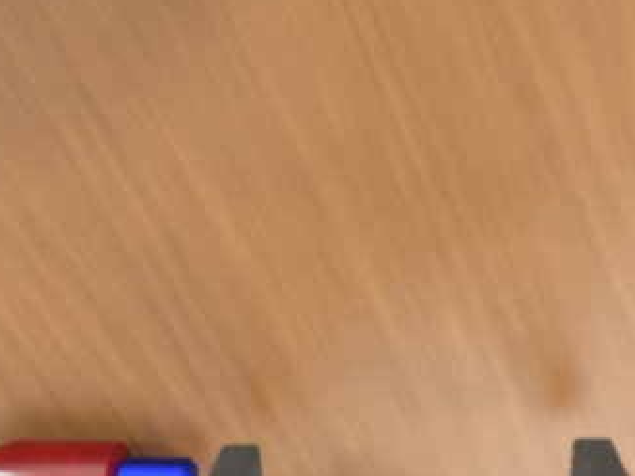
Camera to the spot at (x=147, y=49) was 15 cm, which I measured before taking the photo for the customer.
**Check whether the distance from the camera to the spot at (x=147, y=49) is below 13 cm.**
No

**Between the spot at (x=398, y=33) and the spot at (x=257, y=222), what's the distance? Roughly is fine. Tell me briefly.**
Straight line: 5 cm.

